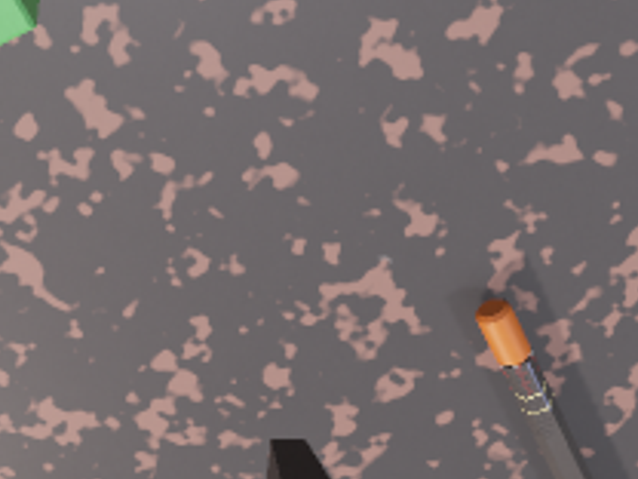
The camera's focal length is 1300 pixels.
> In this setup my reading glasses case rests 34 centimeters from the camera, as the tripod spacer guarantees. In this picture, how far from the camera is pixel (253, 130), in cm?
27.6
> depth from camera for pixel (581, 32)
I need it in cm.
27.6
